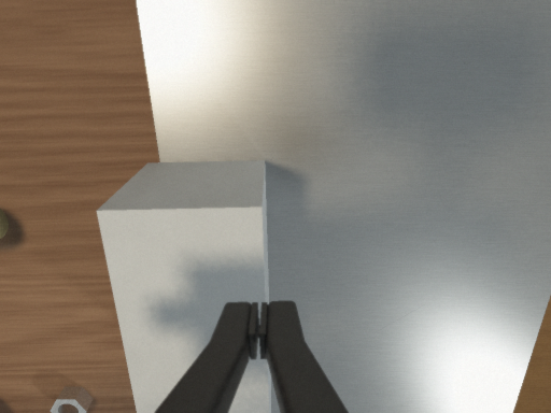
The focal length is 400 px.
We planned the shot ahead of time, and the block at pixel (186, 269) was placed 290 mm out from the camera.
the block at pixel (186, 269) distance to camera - 290 mm
